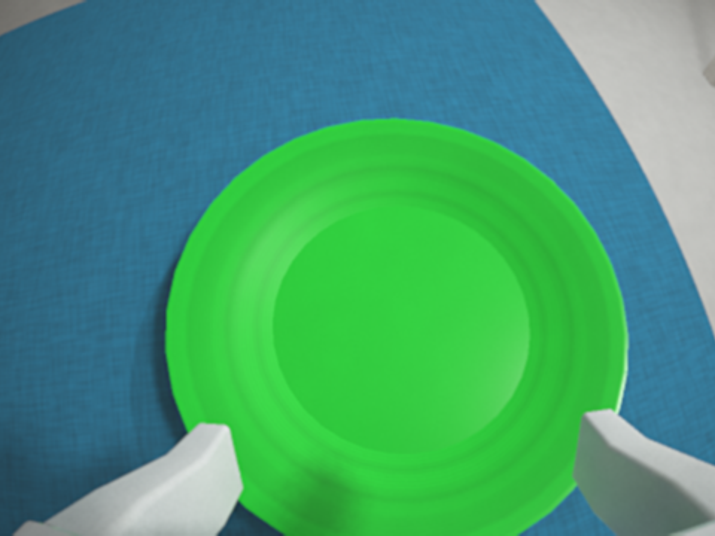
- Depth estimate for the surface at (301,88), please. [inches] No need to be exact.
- 11 in
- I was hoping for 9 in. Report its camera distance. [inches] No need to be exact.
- 11 in
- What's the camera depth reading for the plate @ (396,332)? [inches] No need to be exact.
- 8 in
